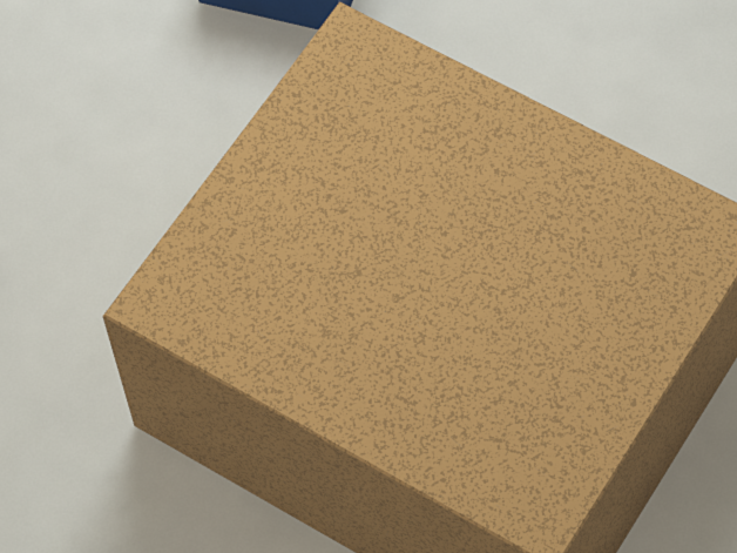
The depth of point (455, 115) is 86 centimetres.
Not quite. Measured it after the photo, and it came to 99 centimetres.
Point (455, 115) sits 99 centimetres from the camera.
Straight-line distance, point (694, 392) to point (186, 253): 20.9 centimetres.
